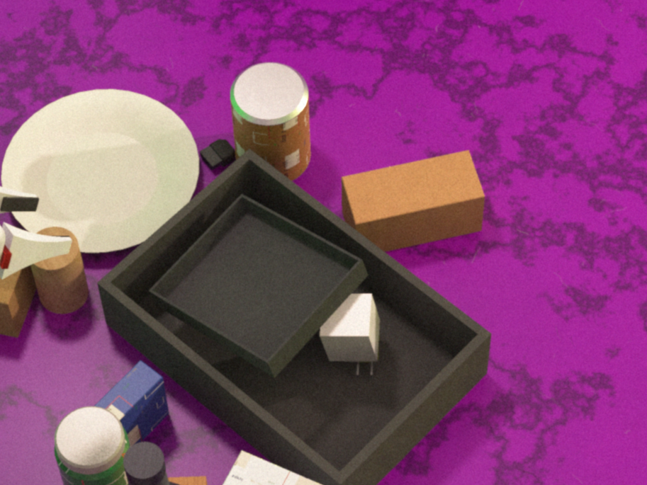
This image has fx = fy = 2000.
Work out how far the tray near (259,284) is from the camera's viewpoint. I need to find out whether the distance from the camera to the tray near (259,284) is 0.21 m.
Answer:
Approximately 1.82 m
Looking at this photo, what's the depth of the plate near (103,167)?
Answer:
Approximately 1.97 m
